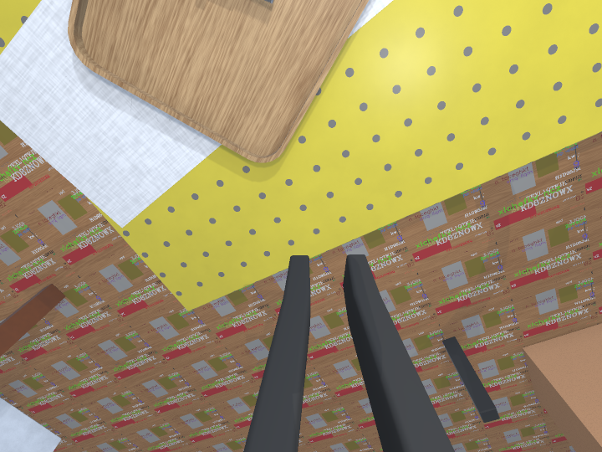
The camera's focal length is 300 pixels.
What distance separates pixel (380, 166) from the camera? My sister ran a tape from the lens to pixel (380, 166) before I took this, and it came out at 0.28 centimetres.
Roughly 40.3 centimetres. The 0.28 centimetres figure must have the wrong number or unit.
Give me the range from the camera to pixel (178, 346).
Roughly 152.4 centimetres
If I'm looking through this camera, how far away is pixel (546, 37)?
Roughly 33.6 centimetres
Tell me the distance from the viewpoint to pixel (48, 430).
Roughly 185 centimetres
